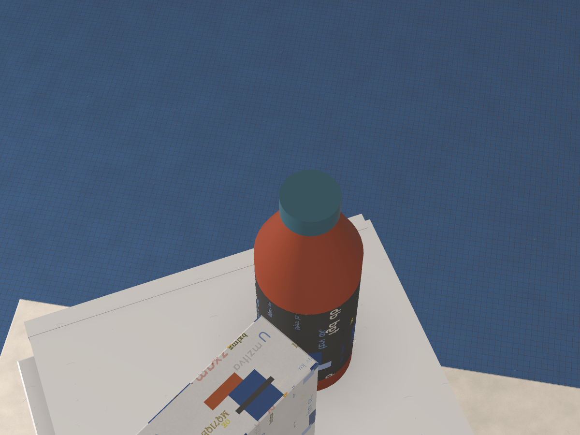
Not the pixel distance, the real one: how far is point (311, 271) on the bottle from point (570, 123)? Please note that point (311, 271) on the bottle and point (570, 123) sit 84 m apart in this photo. I think there's been a mix-up: it looks like 83.7 in, not 84 m.
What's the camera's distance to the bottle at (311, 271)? It's 21.3 in away.
